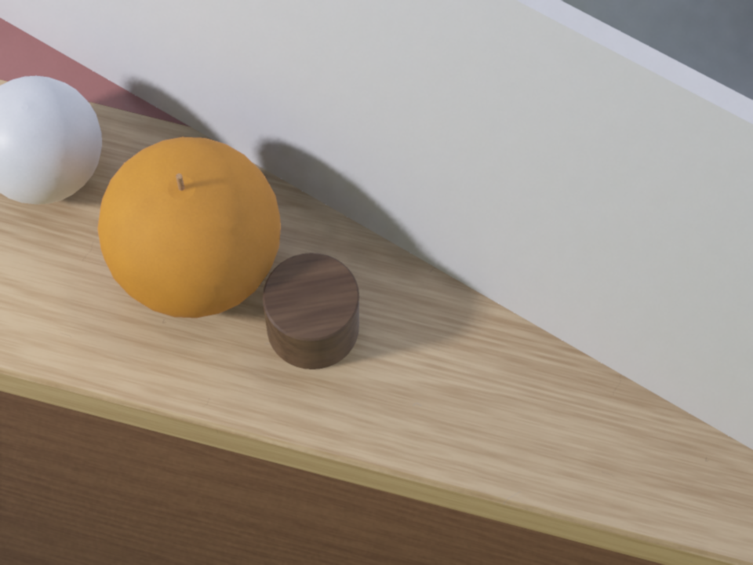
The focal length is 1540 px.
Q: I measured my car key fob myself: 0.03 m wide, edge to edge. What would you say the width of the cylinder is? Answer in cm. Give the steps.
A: Distance from the camera ≈ 64.5 cm
Edges: (264, 311), (358, 311)
Apparent span = 358 − 264 = 94 px
Physical span = distance from the camera × apparent span / focal length = 64.5 × 94 / 1540 = 3.9 cm
